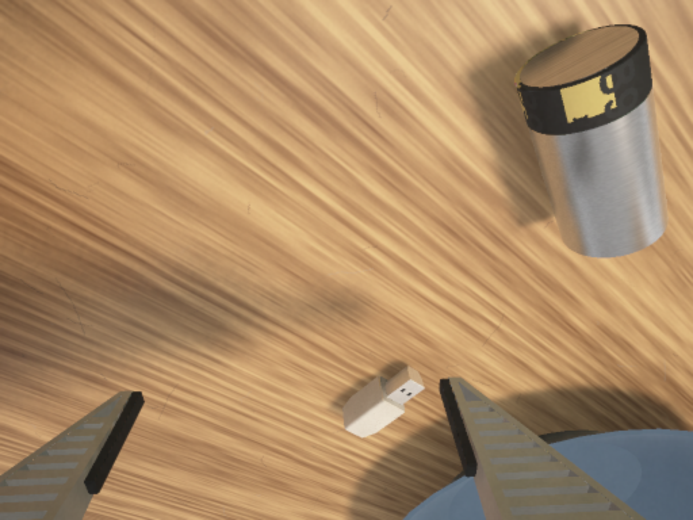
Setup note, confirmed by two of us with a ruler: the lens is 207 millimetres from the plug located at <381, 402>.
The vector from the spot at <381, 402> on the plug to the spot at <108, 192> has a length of 143 millimetres.
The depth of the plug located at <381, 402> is 207 millimetres.
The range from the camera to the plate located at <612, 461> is 276 millimetres.
